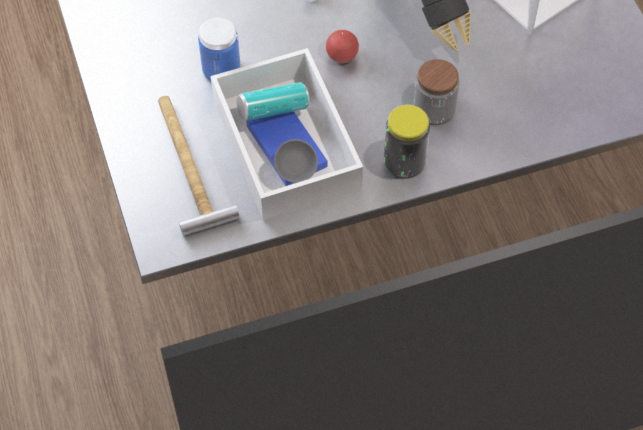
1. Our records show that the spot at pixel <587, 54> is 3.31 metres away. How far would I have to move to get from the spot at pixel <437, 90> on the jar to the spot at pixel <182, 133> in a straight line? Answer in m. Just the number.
0.62
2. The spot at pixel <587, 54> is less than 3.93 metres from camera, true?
Yes
